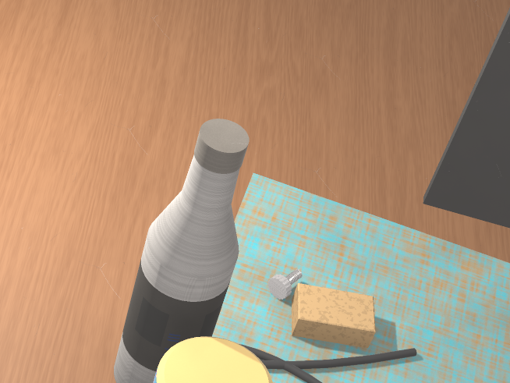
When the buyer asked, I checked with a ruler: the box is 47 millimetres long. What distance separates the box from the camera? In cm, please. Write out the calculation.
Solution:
Physical span ≈ 4.7 cm (from the question)
Edge pixels: (291, 308), (375, 322)
Span in the image = √((375 − 291)² + (322 − 308)²) = 85 px
Focal length ≈ 1270 px
Distance = focal length × physical span / span in the image = 1270 × 4.7 / 85 = 70.2 cm
